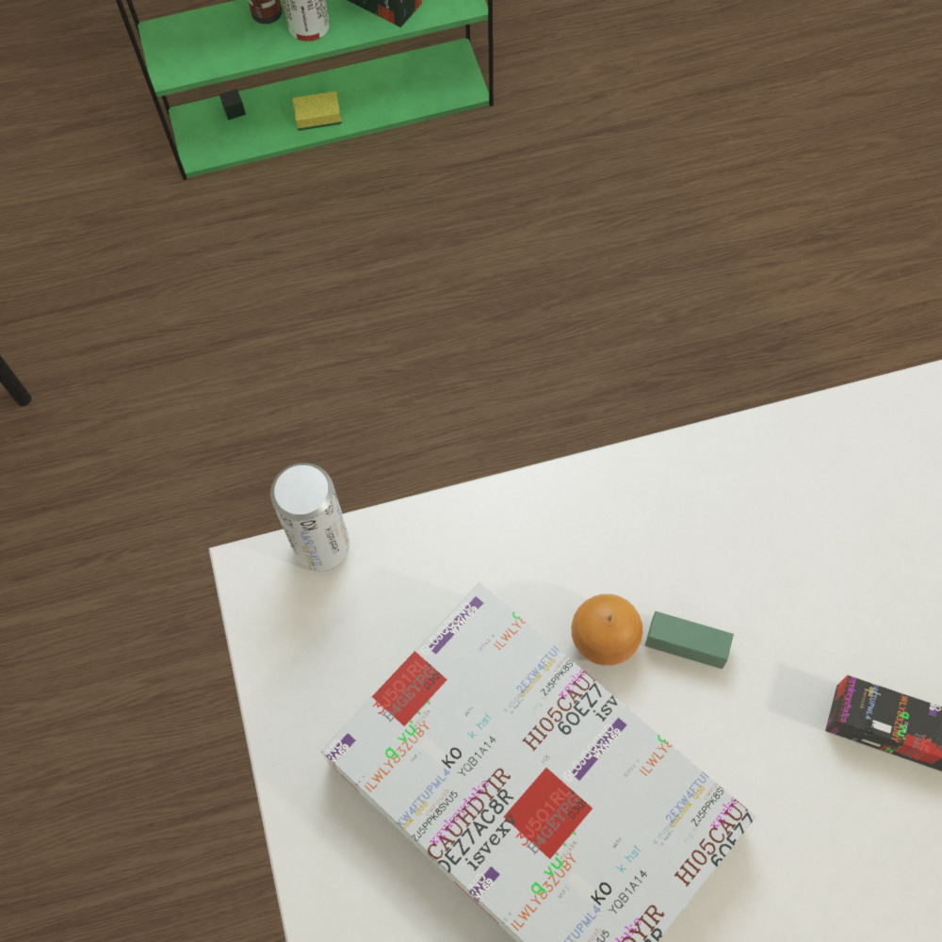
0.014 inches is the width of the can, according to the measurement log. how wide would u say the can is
Roughly 2 inches. The 0.014 inches figure must have the wrong number or unit.
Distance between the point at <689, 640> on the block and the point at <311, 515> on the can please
about 13.7 inches
